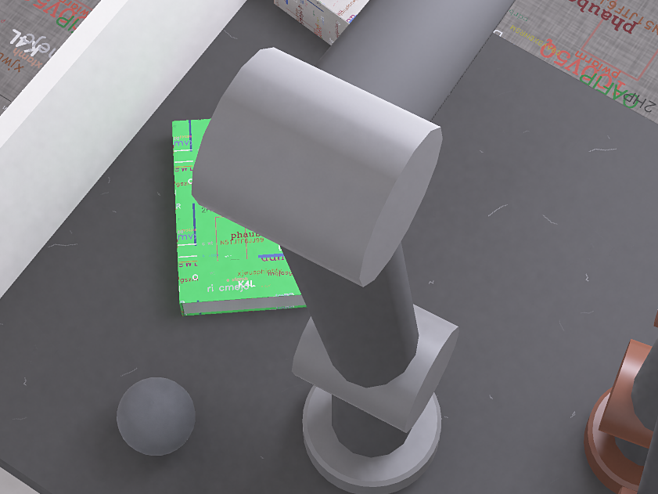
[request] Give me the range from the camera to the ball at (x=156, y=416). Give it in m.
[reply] 1.5
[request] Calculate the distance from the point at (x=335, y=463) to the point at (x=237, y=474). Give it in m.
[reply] 0.1
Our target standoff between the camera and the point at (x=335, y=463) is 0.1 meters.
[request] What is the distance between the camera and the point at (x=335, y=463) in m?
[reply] 1.5
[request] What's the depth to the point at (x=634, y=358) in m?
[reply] 1.4
